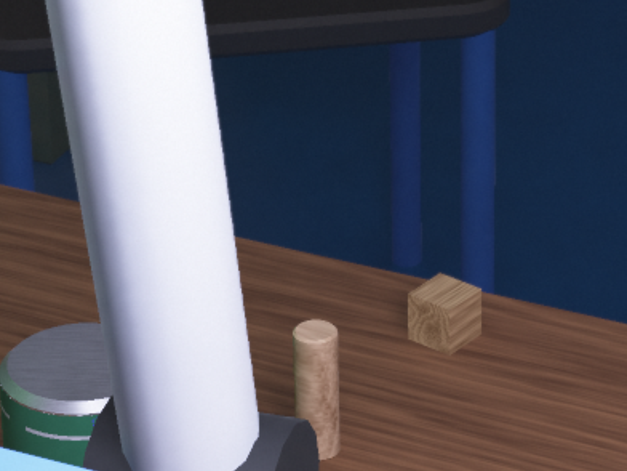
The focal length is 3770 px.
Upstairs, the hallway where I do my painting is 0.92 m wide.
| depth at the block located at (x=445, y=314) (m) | 1.85 |
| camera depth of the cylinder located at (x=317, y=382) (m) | 1.76 |
